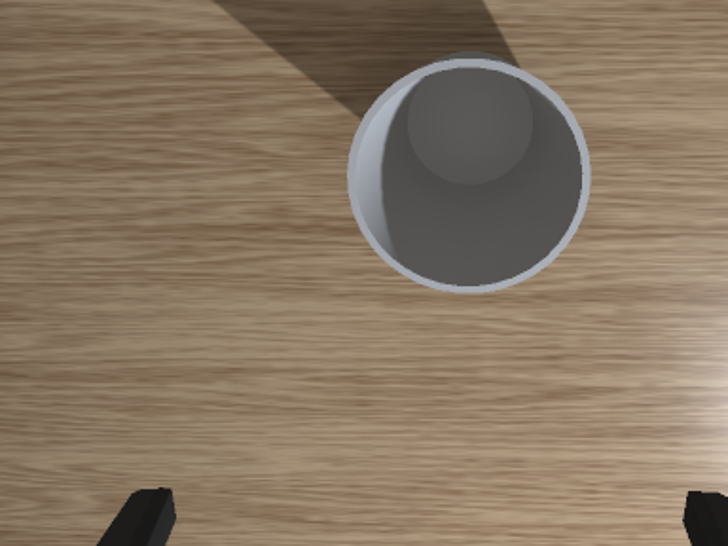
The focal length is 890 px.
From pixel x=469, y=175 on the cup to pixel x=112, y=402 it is 9.1 inches.
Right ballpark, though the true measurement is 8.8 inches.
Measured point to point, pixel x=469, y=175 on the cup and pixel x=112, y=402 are 8.8 inches apart.
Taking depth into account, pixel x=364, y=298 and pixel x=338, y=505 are 5 inches apart.
